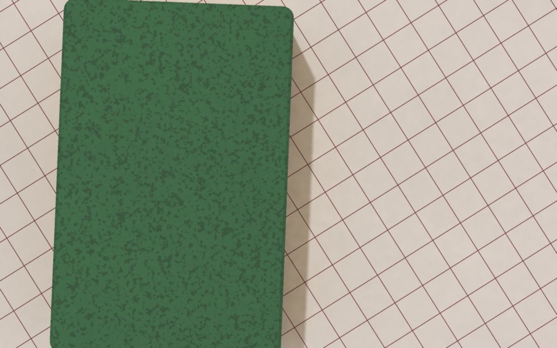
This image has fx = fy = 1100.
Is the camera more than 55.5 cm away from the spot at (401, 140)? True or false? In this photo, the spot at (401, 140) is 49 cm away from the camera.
False
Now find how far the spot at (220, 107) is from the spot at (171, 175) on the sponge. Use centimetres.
3.4 cm
